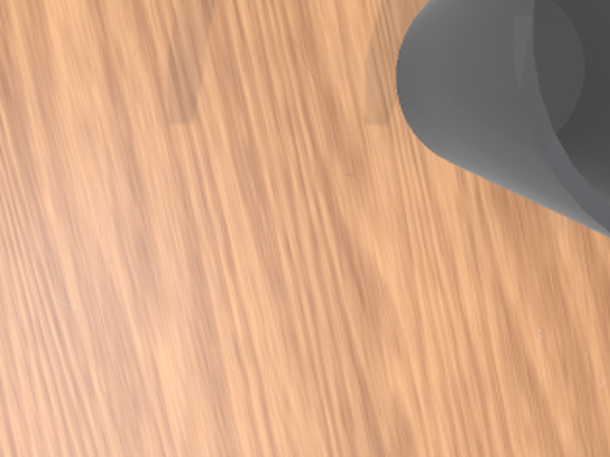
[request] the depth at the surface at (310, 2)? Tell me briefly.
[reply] Roughly 20.8 cm from the viewpoint.
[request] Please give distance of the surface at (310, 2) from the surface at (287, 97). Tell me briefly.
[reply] Just about 2.7 cm.
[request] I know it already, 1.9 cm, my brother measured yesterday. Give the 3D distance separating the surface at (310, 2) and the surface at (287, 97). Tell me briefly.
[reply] I get 1.9 cm.
